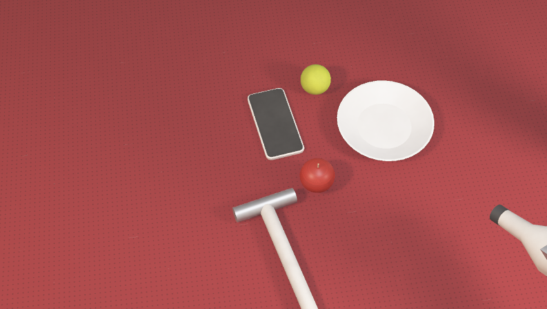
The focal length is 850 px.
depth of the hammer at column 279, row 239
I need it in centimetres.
143 cm.
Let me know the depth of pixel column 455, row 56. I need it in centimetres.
166 cm.
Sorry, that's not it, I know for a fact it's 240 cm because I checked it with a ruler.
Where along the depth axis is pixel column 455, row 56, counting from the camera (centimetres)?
240 cm.
